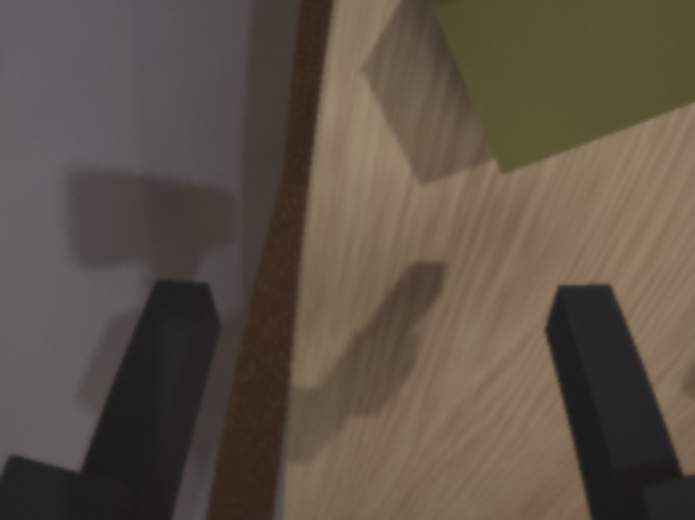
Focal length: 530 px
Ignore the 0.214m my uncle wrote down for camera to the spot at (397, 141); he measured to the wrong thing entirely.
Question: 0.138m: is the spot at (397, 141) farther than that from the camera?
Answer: yep

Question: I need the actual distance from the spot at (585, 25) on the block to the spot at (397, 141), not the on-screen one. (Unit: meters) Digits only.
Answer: 0.08

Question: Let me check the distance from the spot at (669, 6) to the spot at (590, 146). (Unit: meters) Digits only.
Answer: 0.077

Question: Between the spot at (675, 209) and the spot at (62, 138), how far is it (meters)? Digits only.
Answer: 0.23

